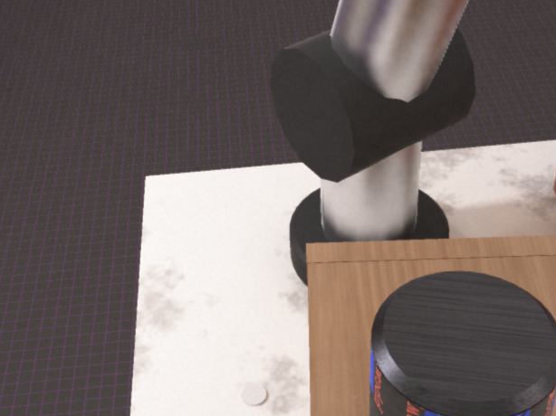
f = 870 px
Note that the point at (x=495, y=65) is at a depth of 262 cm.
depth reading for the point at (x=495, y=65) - 262 cm.
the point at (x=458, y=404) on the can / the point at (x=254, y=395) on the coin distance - 40 cm.
